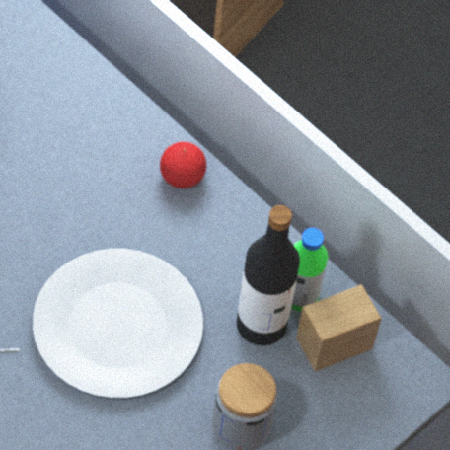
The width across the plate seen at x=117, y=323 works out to 0.25 m.
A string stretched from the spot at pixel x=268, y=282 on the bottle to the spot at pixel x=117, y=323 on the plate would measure 0.28 m.
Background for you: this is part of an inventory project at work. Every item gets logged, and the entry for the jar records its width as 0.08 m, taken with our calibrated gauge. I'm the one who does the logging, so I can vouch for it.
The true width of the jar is 0.08 m.
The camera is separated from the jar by 2.31 m.
